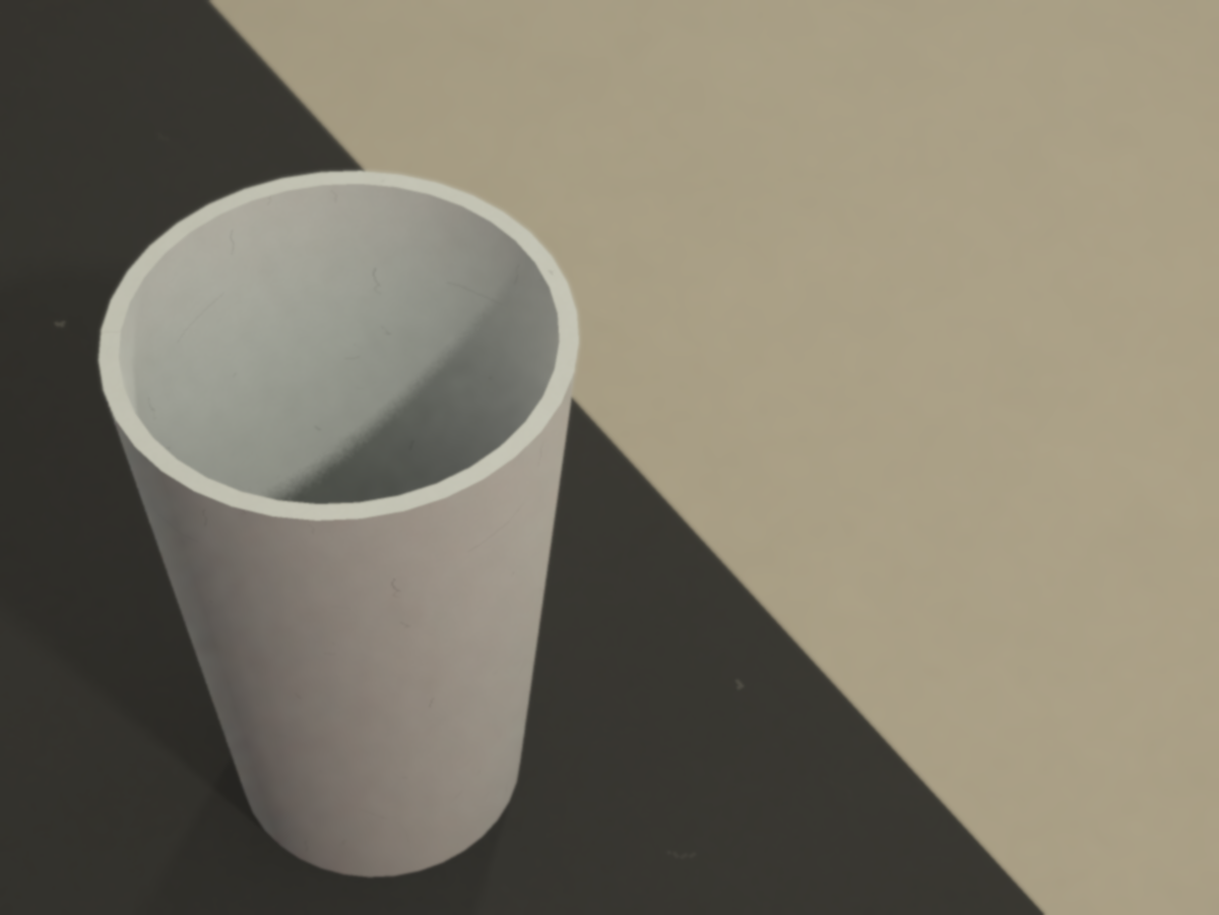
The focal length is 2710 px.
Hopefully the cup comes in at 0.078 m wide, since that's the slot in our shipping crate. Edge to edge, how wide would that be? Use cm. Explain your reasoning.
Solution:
Depth ≈ 42.0 cm
Endpoints: (173, 585), (563, 448)
Apparent span = √((563 − 173)² + (585 − 448)²) = 413 px
Real span = depth × apparent span ÷ focal length = 42.0 × 413 ÷ 2710 = 6.4 cm
